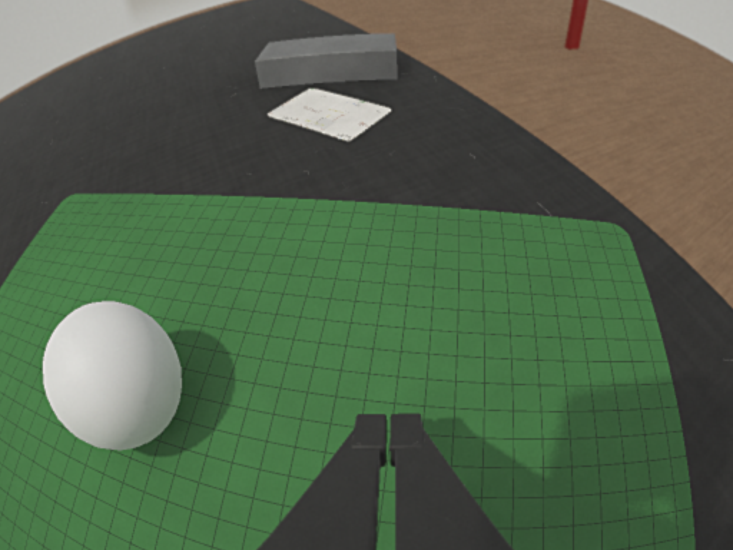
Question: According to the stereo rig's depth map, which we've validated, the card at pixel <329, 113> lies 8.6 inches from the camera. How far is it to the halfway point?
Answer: 4.3 inches.

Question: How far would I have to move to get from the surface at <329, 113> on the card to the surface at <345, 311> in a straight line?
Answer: 5.3 inches.

